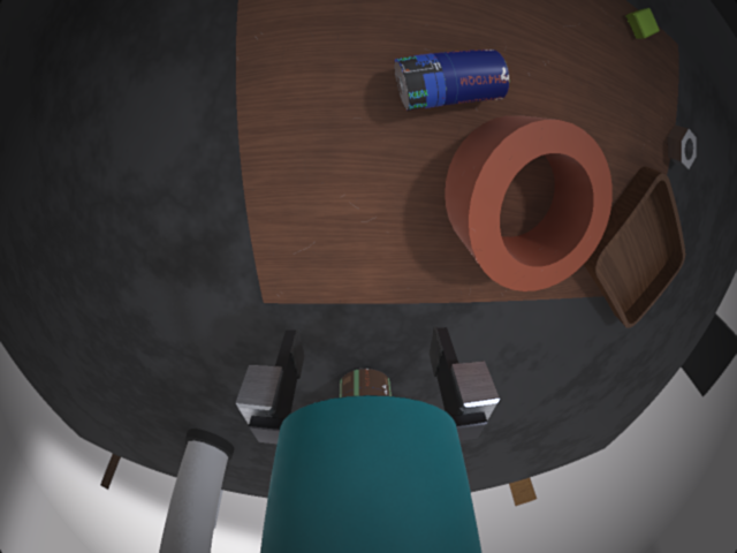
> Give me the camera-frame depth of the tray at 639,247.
It's 8 in away.
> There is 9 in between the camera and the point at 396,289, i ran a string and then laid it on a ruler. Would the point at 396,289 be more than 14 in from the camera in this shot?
no
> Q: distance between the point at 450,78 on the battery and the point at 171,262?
Straight line: 10 in.
